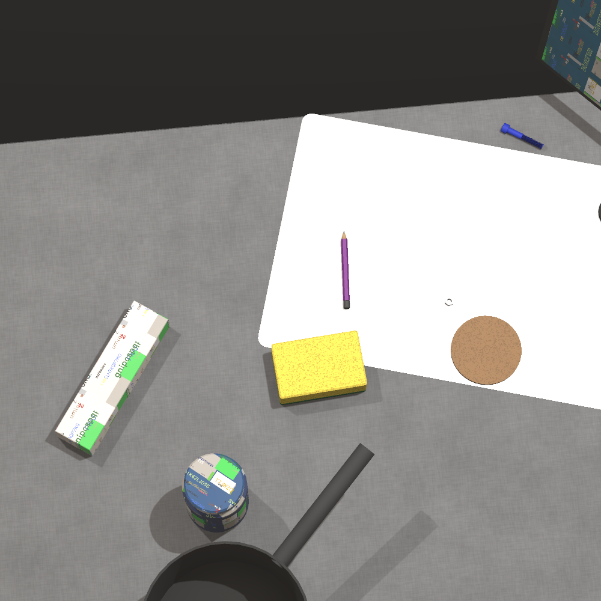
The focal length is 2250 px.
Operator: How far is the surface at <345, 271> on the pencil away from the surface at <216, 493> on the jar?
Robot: 0.36 metres.
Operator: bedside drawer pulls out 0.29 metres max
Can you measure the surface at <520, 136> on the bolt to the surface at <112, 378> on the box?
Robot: 0.61 metres.
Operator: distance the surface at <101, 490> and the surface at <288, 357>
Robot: 0.28 metres.
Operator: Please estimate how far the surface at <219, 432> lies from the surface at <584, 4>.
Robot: 0.69 metres.
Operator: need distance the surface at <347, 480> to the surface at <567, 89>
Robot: 1.27 metres.
